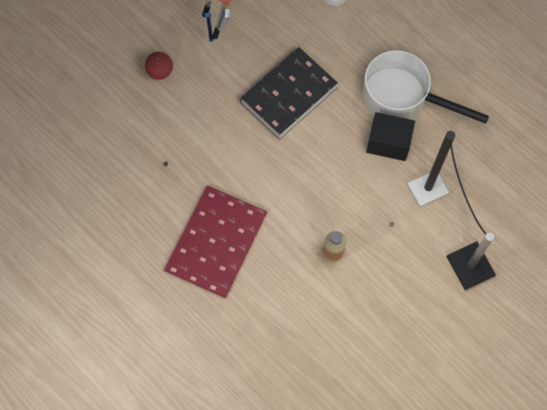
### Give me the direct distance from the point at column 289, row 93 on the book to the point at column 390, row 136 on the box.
Around 1 foot, point to point.

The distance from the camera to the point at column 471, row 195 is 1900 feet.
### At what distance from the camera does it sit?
Roughly 9.3 feet. The 1900 feet figure must have the wrong number or unit.

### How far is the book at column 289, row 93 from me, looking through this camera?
9.4 feet or so.

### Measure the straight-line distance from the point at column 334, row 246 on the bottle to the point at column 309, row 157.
About 1 foot.

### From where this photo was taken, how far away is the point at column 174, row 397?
8.7 feet.

